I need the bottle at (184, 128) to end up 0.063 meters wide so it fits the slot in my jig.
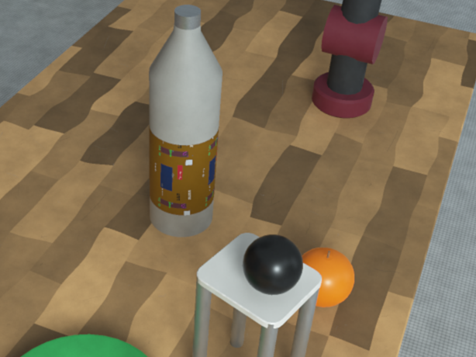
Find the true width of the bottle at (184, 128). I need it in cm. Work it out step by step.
Distance ≈ 91.6 cm
Edges: (149, 121), (219, 121)
Size in pixels = 219 − 149 = 70 px
Focal length ≈ 750 px
Actual size = distance × size in pixels ÷ focal length = 91.6 × 70 ÷ 750 = 8.5 cm
